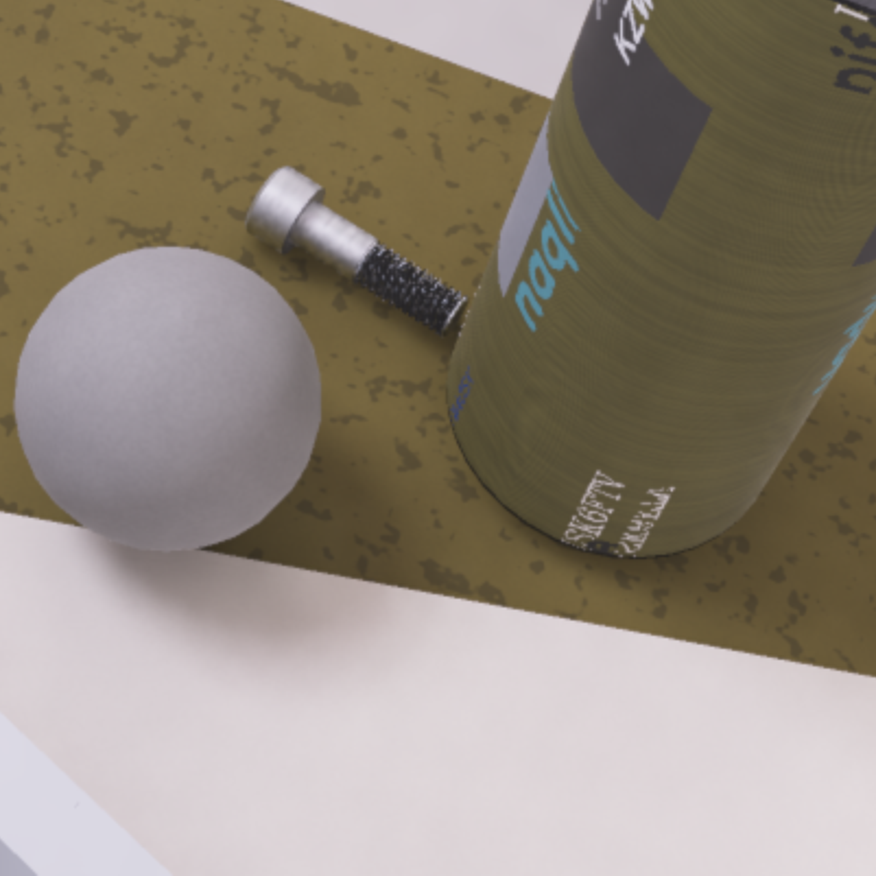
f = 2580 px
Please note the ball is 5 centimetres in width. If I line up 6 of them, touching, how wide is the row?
It works out to 30 centimetres.
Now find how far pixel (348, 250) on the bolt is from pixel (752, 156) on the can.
It comes to 12.9 centimetres.
